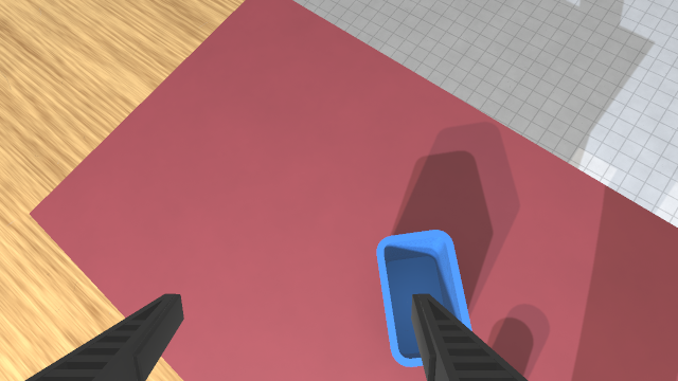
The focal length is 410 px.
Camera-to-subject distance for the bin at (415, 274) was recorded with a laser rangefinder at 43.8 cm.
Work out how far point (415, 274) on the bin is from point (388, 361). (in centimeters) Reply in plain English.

It comes to 9.1 cm.

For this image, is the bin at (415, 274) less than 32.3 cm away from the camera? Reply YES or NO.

NO

